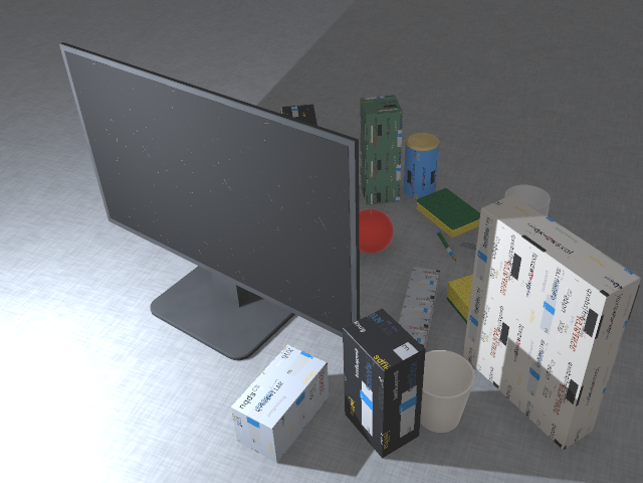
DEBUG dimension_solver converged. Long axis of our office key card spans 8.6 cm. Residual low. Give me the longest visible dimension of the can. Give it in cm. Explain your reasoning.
Depth: about 140.8 cm
Opposite edges: (420, 197), (422, 133)
Size in pixels = sqrt((422 - 420)^2 + (197 - 133)^2) = 64 px
Focal length: about 710 px
Physical size = depth * size in pixels / focal length = 140.8 * 64 / 710 = 12.7 cm
